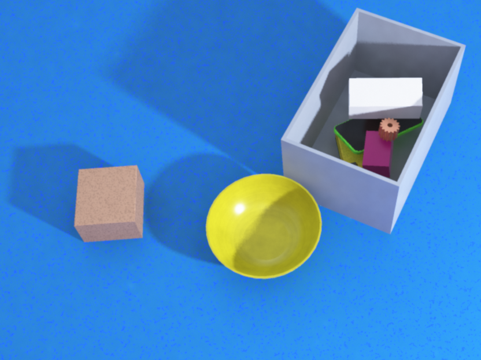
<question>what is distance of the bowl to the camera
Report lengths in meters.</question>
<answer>around 1.3 meters</answer>
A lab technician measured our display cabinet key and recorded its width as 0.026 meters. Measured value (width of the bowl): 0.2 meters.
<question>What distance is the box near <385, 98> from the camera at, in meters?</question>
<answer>around 1.4 meters</answer>
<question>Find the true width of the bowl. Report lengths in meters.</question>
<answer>0.2 meters</answer>
